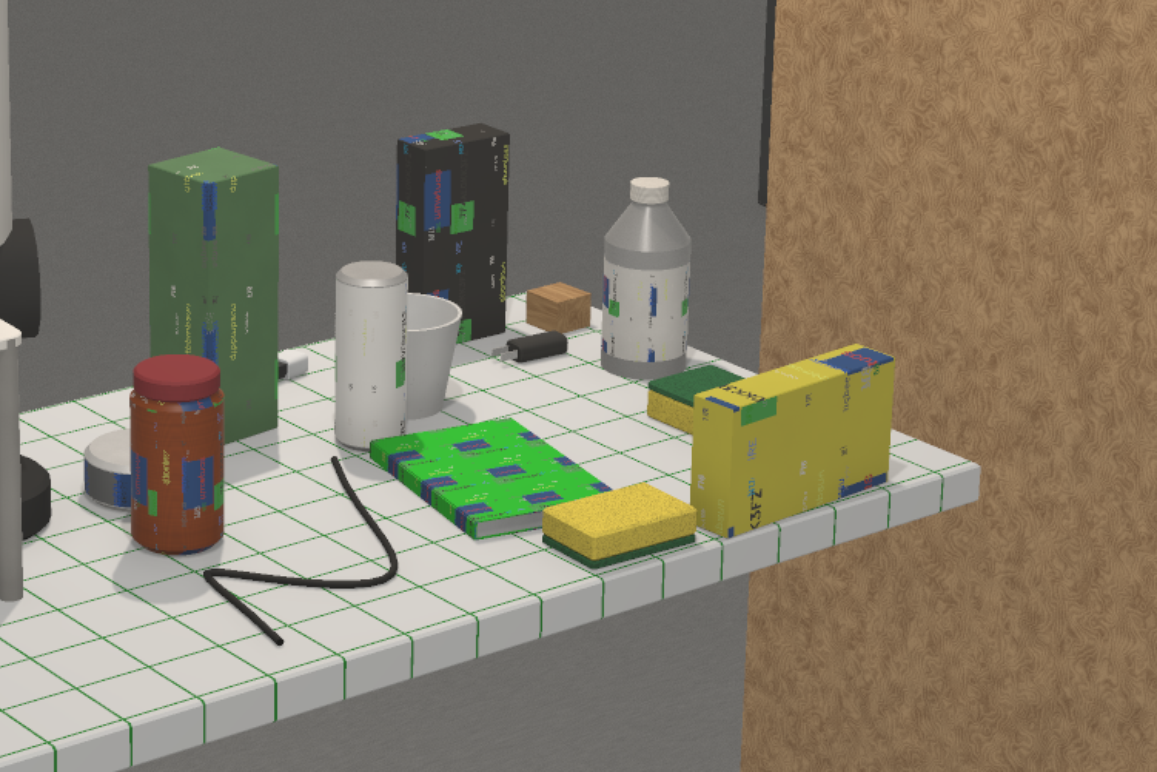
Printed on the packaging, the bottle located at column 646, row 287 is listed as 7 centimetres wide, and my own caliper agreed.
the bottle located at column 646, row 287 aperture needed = 7 centimetres
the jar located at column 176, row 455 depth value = 244 centimetres
